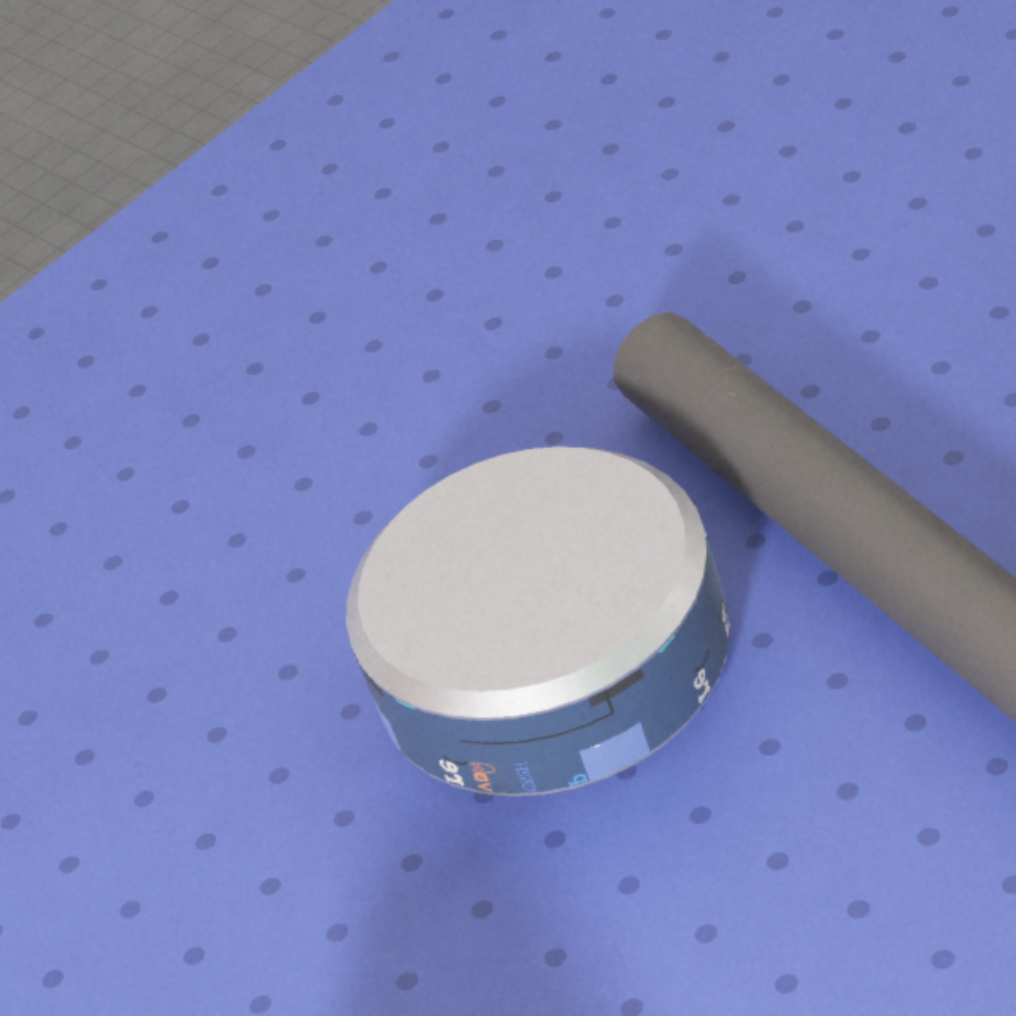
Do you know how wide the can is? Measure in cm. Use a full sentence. Measured across, the can comes to 8.2cm.
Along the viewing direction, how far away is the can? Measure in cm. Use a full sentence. The depth of the can is 68.9cm.
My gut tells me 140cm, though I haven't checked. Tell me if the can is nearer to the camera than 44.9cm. No.
